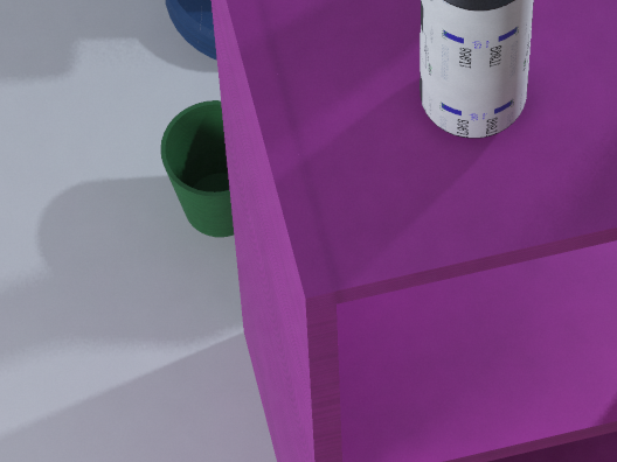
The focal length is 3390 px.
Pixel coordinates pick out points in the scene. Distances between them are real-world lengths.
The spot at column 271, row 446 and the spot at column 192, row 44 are 0.3 m apart.
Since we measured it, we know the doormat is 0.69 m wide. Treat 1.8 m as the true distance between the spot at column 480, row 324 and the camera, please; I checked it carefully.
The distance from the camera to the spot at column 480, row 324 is 1.8 m.
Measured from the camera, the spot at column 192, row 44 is 2.16 m away.
